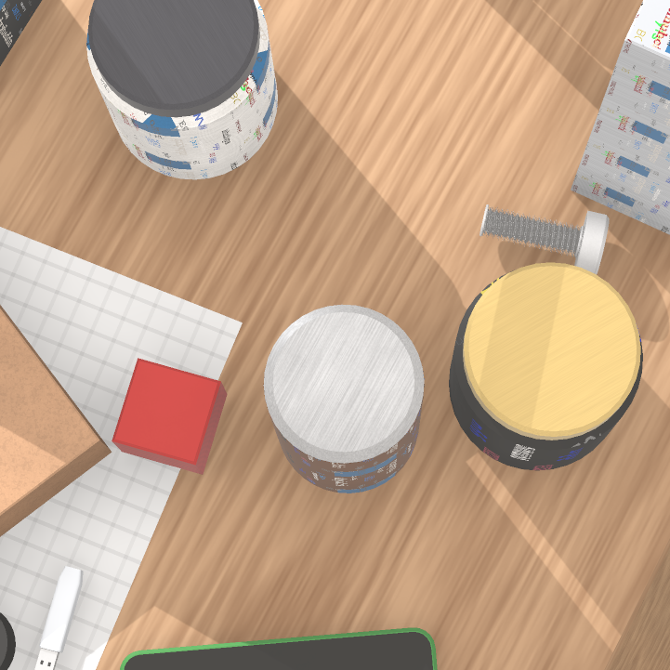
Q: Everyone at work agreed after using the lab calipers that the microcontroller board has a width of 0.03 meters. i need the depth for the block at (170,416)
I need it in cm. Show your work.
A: Real size ≈ 4.3 cm
Edges: (123, 402), (215, 429)
Size in the image = √((215 - 123)² + (429 - 402)²) = 96 px
Focal length ≈ 2020 px
Depth = focal length · real size / size in the image = 2020 · 4.3 / 96 = 90.5 cm
